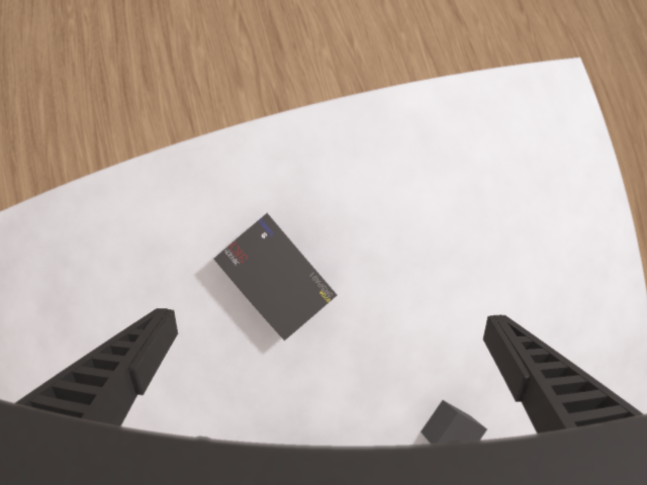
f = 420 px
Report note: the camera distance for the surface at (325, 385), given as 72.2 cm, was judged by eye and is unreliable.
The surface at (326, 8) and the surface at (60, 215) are 98.7 cm apart.
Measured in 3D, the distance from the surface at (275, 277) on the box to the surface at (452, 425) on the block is 18.3 cm.
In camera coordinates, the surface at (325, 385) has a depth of 33.1 cm.
